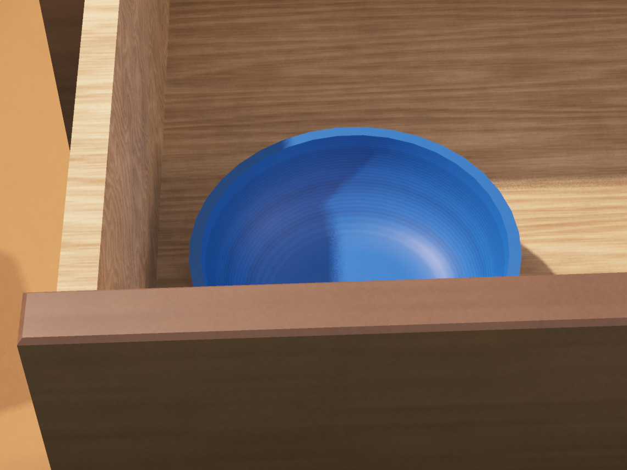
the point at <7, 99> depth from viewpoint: 1.26 meters
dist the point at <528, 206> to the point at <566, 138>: 0.03 meters
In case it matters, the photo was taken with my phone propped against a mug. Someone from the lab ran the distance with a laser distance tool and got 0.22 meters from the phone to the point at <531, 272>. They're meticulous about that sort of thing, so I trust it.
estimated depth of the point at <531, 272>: 0.22 meters
